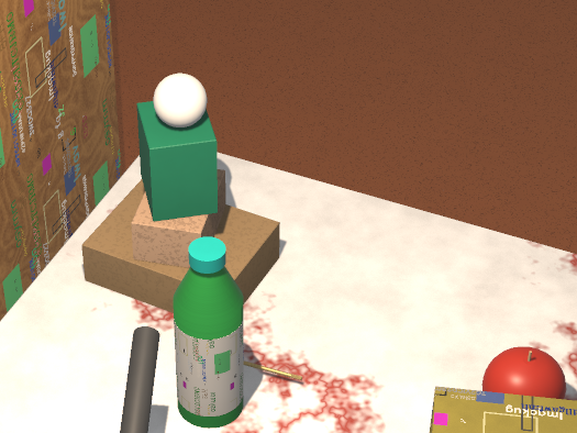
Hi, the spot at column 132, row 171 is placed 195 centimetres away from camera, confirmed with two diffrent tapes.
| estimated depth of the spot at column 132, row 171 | 195 centimetres |
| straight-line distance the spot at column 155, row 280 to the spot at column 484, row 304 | 39 centimetres |
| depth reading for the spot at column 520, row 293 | 179 centimetres |
